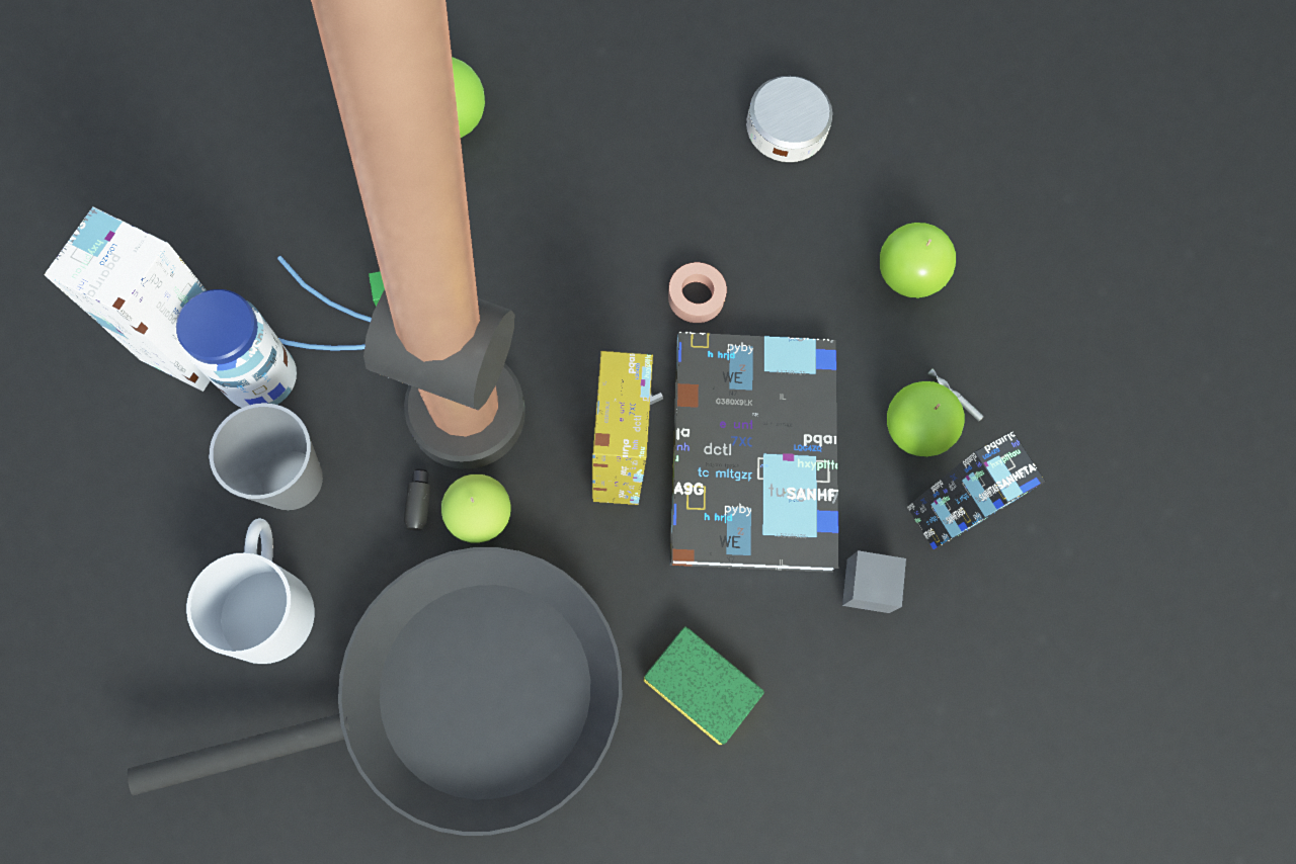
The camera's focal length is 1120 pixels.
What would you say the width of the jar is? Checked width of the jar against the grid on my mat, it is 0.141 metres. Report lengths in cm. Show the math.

True span ≈ 14.1 cm (given)
There's nothing to calculate: the width is 14.1 cm.
